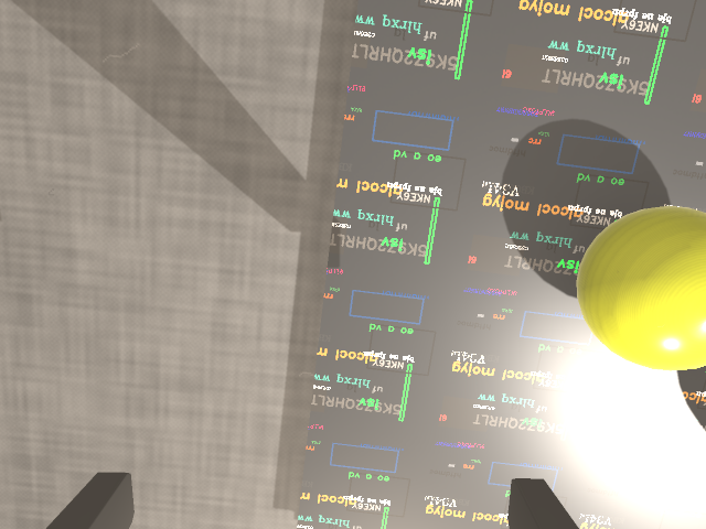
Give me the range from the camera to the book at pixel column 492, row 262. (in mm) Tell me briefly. Around 168mm.
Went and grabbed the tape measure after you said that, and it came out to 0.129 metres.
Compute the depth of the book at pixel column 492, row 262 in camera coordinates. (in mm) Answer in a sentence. No need to estimate: it's 129mm.
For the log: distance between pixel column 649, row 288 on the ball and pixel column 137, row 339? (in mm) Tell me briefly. 119mm
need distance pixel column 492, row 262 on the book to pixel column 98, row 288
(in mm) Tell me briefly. 98mm
